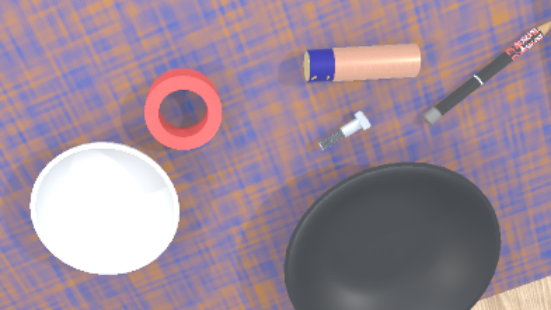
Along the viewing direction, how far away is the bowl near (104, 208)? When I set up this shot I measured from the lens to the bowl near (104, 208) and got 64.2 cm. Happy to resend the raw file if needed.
64.2 cm, going by the figure you gave.

